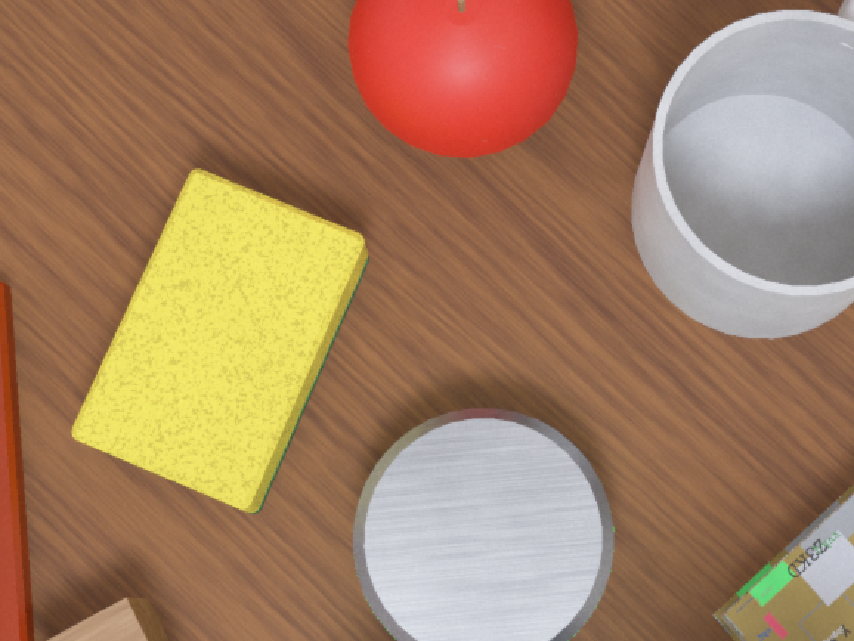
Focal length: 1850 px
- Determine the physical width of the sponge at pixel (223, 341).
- It measures about 6.8 centimetres.
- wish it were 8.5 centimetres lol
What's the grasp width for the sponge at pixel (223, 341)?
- The sponge at pixel (223, 341): about 6.8 centimetres.
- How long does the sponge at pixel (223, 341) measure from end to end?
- 9.9 centimetres end to end.
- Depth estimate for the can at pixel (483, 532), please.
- Looks like 59.7 centimetres.
